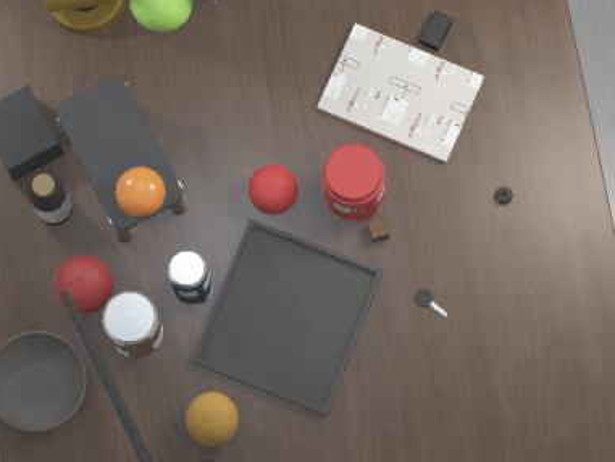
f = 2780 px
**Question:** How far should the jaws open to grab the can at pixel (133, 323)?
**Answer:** 7 cm

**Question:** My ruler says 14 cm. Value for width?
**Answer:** 14 cm

